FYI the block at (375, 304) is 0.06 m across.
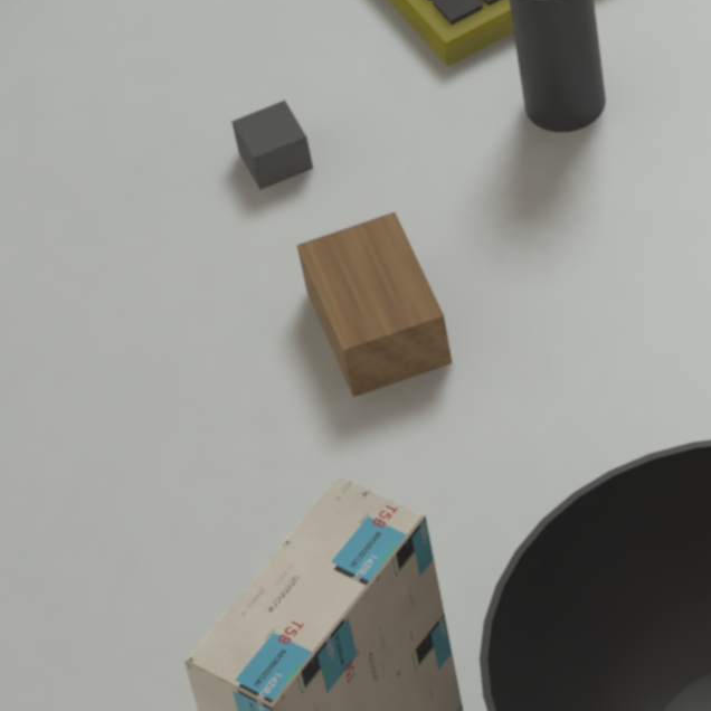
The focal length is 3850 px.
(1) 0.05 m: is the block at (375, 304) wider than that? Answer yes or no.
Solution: Yes.
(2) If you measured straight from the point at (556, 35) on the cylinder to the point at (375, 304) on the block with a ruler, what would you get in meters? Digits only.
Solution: 0.18
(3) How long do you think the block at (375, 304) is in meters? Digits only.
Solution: 0.09
